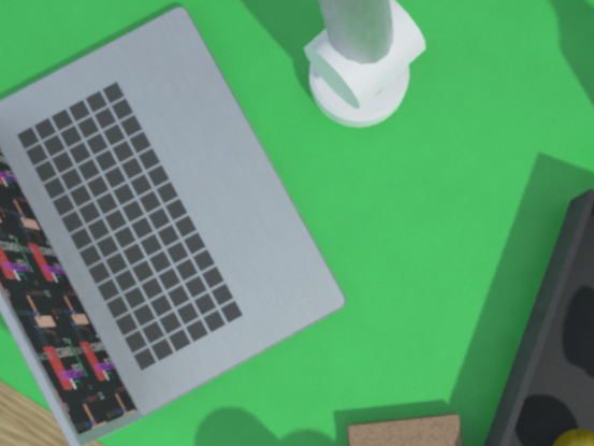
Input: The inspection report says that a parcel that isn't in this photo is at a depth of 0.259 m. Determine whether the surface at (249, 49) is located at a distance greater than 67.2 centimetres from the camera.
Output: Yes
